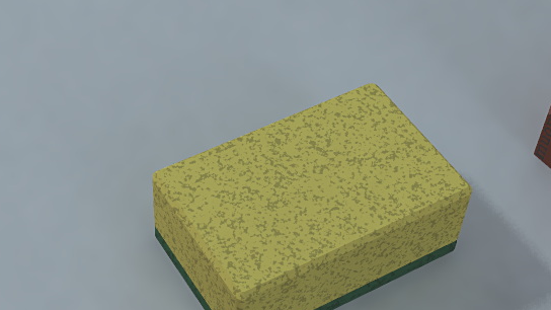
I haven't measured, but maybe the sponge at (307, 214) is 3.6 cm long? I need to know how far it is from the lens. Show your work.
Physical size ≈ 10.9 cm
Opposite edges: (179, 272), (435, 147)
Size in the image = √((435 - 179)² + (272 - 147)²) = 285 px
Focal length ≈ 1110 px
Distance = focal length × physical size / size in the image = 1110 × 10.9 / 285 = 42.5 cm
